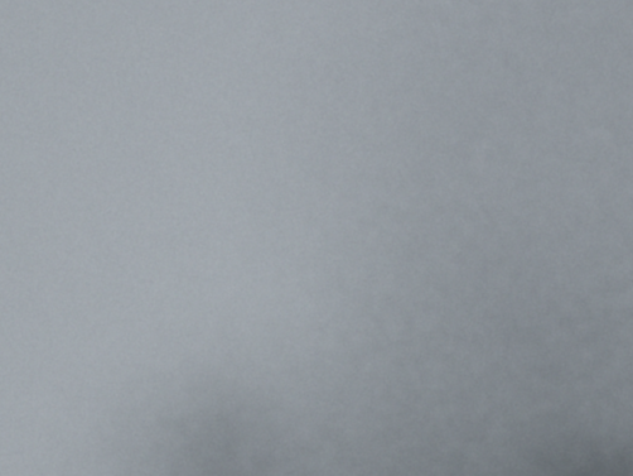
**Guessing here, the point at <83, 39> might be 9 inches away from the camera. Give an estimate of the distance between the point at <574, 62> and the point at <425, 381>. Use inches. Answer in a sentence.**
They're about 3 inches apart.

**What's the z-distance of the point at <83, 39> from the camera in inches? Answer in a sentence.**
The point at <83, 39> sits about 6.8 inches away.

